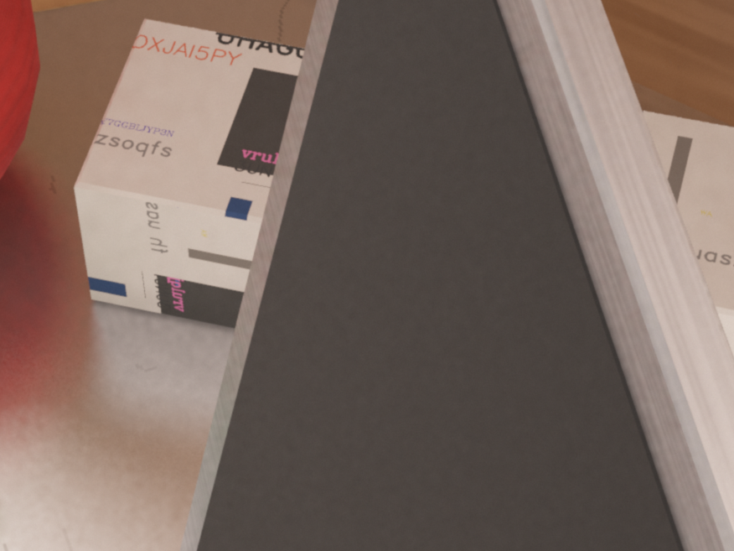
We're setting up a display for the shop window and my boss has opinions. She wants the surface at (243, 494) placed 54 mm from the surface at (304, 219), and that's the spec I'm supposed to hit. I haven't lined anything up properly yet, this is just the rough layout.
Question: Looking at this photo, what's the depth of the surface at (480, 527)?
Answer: 306 mm.

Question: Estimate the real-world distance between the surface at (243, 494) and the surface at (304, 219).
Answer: 63 mm.

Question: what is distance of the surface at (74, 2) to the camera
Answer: 582 mm.

